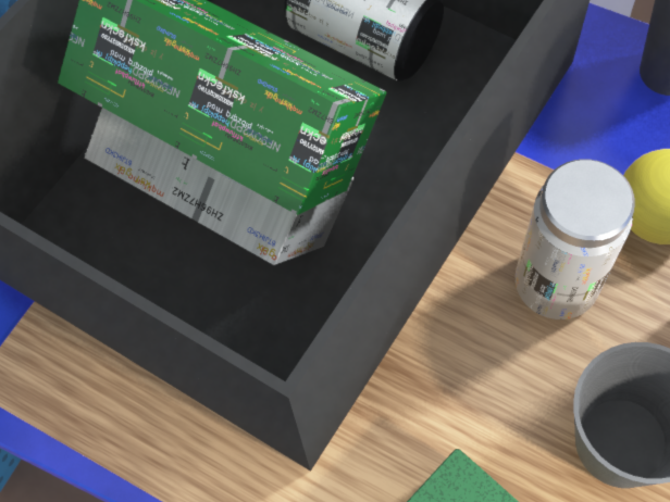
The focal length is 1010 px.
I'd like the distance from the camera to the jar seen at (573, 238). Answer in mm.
about 618 mm
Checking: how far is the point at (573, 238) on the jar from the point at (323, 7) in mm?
about 294 mm
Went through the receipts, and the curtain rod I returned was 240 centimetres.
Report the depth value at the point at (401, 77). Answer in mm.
about 800 mm
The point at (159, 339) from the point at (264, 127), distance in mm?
about 143 mm
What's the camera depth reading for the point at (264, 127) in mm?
about 618 mm
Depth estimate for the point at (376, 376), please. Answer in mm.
about 722 mm
